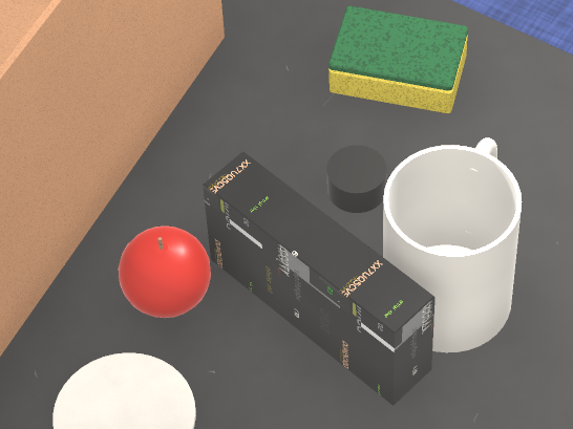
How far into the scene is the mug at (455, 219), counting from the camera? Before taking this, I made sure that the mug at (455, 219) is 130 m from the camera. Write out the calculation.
130 m can't be right, so I'll go by the picture.
Actual span ≈ 13.7 cm
Endpoints: (452, 145), (452, 351)
Span in the image = 351 - 145 = 206 px
Focal length ≈ 2040 px
Distance = focal length × actual span / span in the image = 2040 × 13.7 / 206 = 135.7 cm
